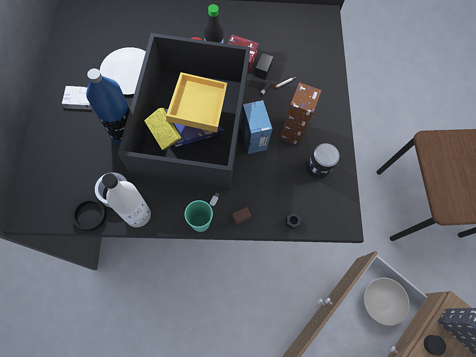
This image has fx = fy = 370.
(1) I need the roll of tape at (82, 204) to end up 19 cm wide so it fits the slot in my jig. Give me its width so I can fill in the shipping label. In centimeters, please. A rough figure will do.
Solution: Approx. 10 cm.
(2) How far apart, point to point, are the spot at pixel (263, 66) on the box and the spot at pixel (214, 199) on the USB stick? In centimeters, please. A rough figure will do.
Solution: Approx. 48 cm.
